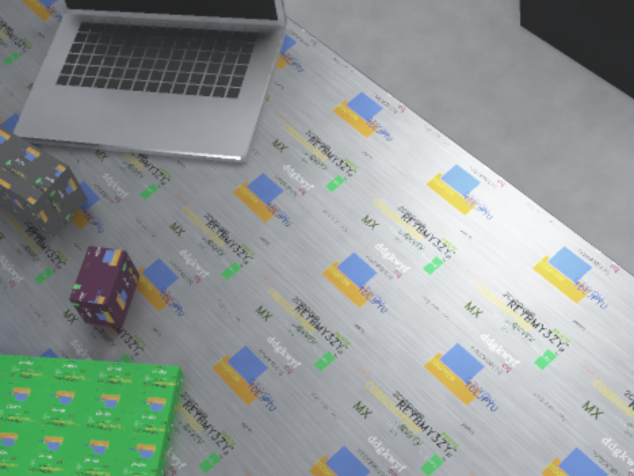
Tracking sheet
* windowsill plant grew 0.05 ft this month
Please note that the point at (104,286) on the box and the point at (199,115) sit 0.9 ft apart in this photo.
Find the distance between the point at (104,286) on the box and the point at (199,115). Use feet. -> I get 0.9 ft.
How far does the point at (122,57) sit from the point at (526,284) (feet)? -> 2 ft
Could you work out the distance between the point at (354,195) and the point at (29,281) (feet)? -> 1.3 ft
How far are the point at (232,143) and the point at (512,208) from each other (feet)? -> I get 1.1 ft.
